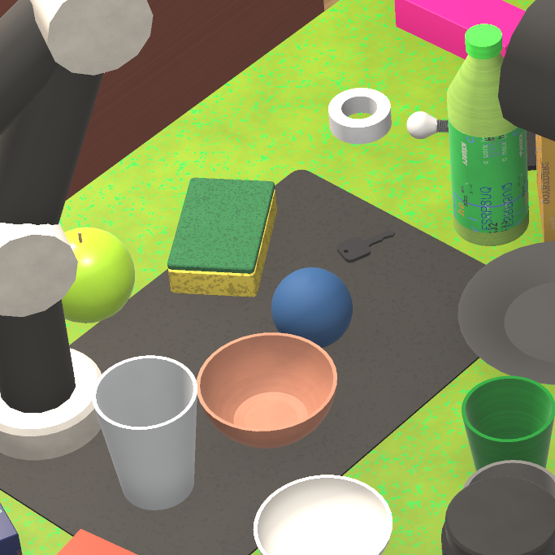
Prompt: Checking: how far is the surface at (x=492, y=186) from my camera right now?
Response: 8.7 feet.

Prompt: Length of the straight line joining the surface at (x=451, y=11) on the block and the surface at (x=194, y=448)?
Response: 1.9 feet.

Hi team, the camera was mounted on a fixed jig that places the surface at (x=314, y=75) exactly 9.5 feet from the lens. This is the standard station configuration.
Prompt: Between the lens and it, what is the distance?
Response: 9.5 feet.

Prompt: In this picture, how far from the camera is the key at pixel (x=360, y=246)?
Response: 8.9 feet.

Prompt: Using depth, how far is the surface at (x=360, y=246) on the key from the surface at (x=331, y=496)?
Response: 1 foot.

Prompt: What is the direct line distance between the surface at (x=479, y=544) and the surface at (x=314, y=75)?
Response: 2.5 feet.

